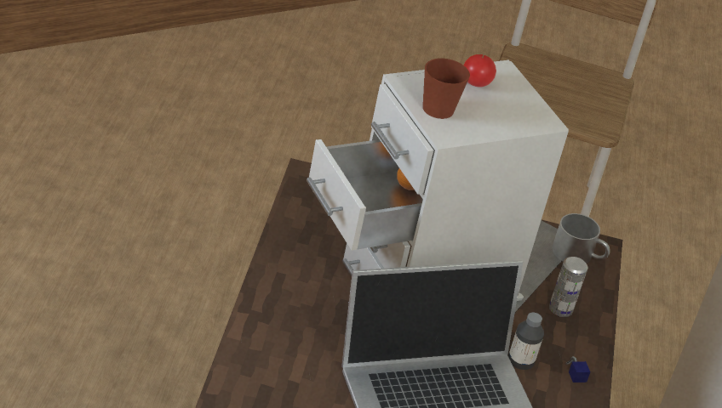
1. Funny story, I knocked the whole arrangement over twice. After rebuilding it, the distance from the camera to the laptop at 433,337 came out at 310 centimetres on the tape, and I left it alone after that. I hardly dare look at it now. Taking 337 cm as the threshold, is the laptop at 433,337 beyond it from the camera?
no
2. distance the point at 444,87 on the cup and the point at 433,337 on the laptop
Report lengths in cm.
53 cm
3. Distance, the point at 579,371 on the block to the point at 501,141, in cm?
53 cm
